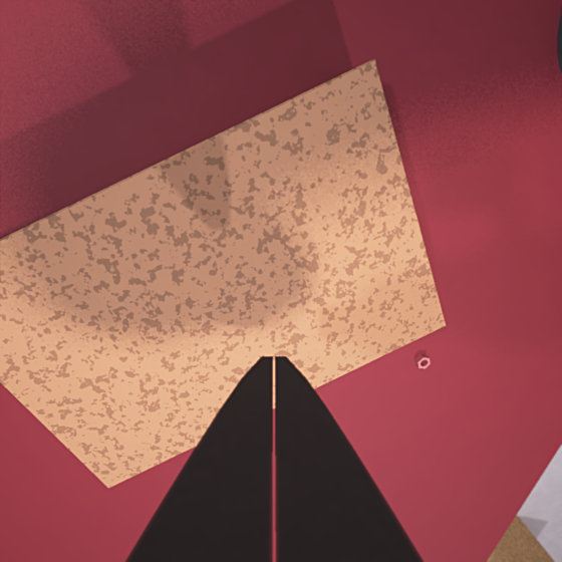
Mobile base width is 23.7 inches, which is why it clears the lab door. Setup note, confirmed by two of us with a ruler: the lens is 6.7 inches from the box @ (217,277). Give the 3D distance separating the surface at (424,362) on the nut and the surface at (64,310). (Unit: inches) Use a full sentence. The straight-line distance between the surface at (424,362) on the nut and the surface at (64,310) is 9.4 inches.
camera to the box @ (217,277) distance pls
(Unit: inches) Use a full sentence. The box @ (217,277) has a depth from the camera of 6.7 inches.
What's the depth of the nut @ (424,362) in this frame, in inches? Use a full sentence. Seen from the camera, the nut @ (424,362) lies at a depth of 10.6 inches.
